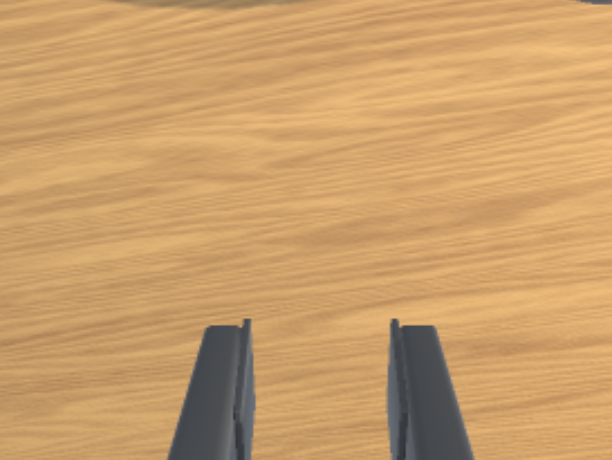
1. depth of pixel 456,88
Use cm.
29.1 cm
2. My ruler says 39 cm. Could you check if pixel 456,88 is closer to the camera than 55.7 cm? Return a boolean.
true
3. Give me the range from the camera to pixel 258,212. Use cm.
42.7 cm
